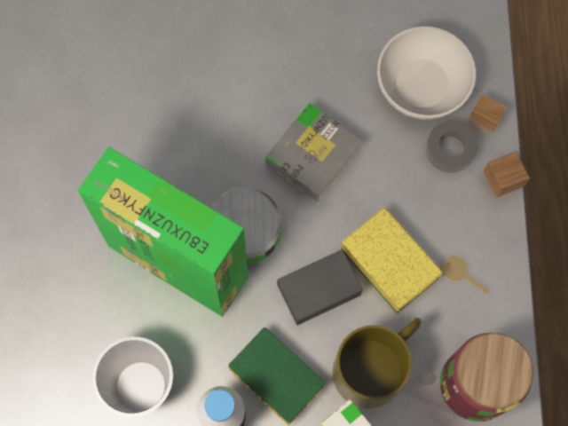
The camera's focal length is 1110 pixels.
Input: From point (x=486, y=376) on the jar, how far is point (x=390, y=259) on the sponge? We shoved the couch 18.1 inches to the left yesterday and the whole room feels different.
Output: Straight line: 7.3 inches.
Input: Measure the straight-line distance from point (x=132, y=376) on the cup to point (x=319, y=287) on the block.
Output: Roughly 9.1 inches in a straight line.
